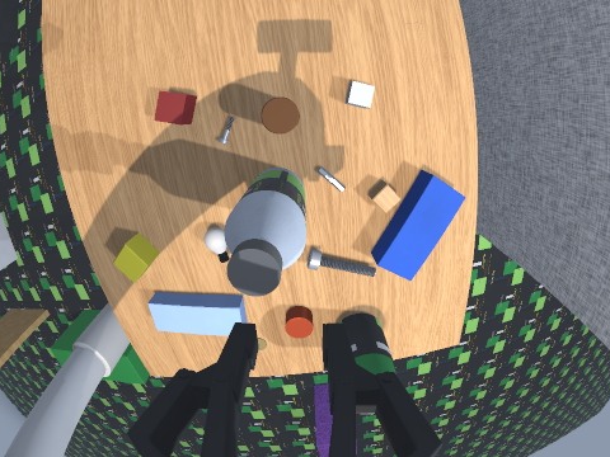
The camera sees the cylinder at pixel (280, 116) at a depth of 0.227 m.
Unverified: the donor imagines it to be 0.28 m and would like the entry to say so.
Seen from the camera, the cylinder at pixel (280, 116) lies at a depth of 0.227 m.
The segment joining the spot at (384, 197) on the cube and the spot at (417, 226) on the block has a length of 0.047 m.
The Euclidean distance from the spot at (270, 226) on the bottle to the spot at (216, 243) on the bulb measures 0.151 m.
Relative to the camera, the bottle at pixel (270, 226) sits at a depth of 0.176 m.
